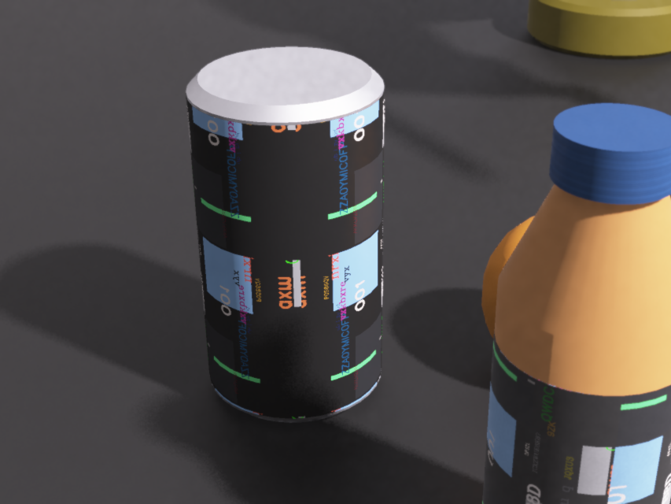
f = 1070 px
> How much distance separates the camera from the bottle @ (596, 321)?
25.1 cm
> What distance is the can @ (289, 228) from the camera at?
34.8 cm
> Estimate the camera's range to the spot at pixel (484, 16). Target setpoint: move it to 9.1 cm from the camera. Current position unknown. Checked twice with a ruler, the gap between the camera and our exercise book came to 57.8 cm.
83.3 cm
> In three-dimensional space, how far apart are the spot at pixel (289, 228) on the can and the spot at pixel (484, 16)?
53.1 cm
